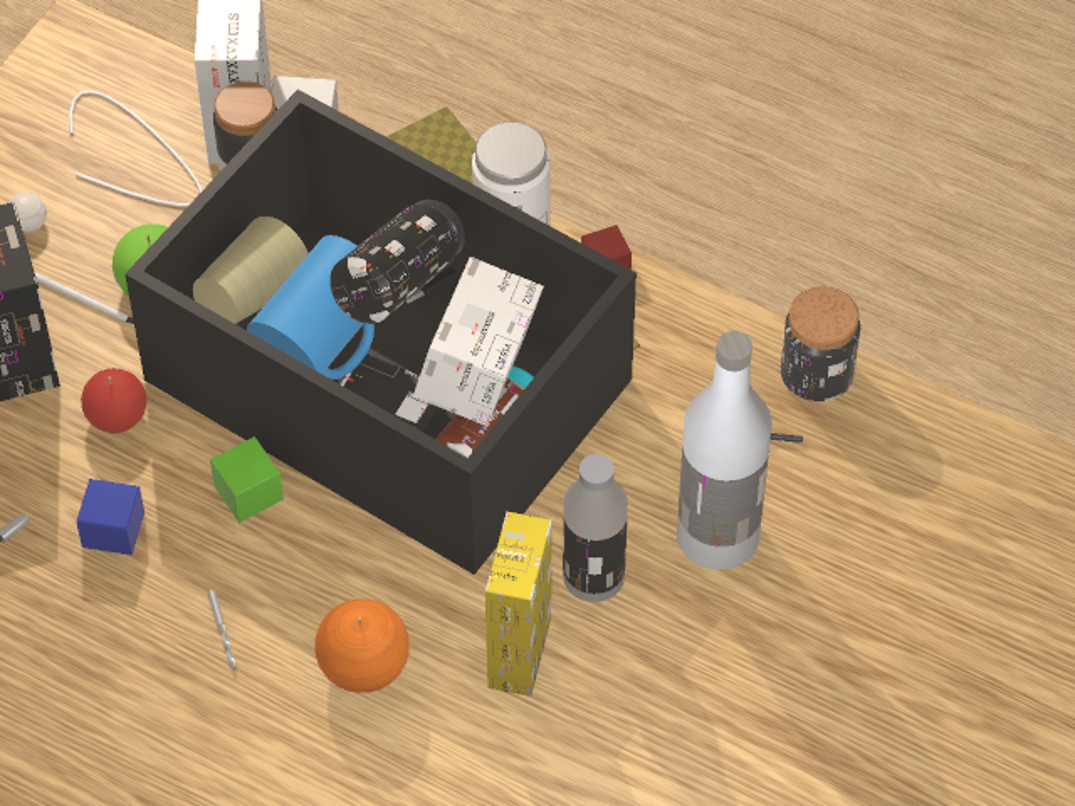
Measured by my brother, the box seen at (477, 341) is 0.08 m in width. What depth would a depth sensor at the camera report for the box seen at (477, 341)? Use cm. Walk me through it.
Actual span = 8.0 cm, as given
Edges: (441, 325), (515, 356)
Span in the image = √((515 - 441)² + (356 - 325)²) = 80 px
Focal length ≈ 3210 px
Depth = focal length × actual span / span in the image = 3210 × 8.0 / 80 = 321.0 cm
